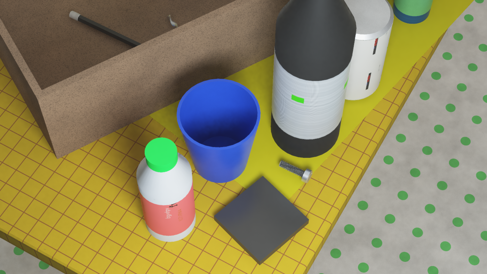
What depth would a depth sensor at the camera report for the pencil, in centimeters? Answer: 114.4 cm
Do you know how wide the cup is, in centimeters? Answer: 8 cm
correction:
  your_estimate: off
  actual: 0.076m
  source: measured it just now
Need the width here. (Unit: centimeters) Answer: 7.6 cm
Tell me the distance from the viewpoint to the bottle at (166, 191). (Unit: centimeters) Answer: 88 cm
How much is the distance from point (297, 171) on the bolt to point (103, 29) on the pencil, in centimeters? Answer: 27.3 cm
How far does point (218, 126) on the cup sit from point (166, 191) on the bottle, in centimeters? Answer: 14.8 cm
